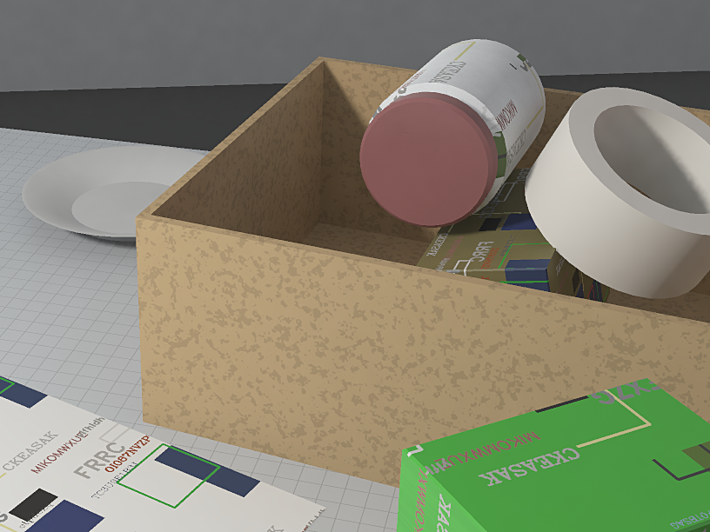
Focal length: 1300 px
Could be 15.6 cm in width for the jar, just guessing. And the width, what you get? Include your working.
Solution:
Depth ~ 67.5 cm
Endpoints: (404, 83), (503, 182)
Apparent size = sqrt((503 - 404)**2 + (182 - 83)**2) = 140 px
Real size = depth * apparent size / focal length = 67.5 * 140 / 1300 = 7.3 cm
